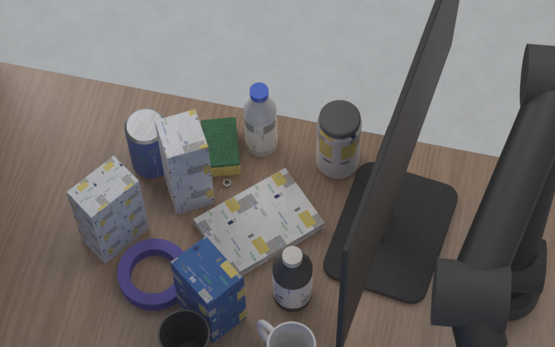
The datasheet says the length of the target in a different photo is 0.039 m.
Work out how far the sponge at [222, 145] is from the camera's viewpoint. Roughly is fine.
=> ~2.3 m
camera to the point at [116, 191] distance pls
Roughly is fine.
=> ~2.1 m
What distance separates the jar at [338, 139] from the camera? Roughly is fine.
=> ~2.2 m
